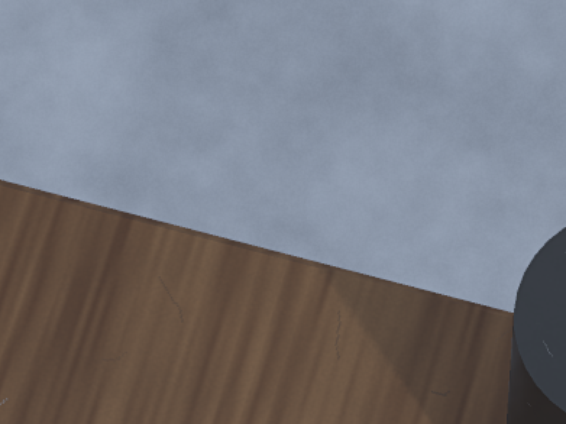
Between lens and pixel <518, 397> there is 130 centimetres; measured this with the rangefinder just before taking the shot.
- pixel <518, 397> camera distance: 130 centimetres
